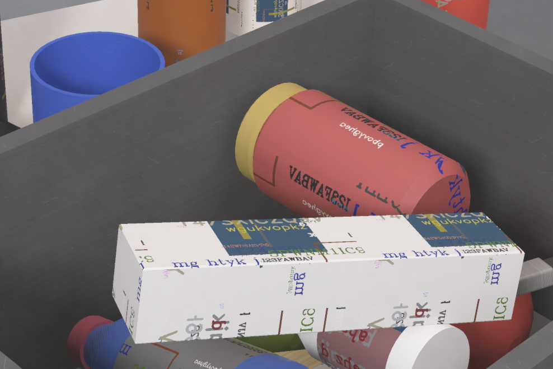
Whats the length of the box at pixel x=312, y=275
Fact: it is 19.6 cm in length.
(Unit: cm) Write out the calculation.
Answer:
Physical size = 19.6 cm, as given
So the length is 19.6 cm.
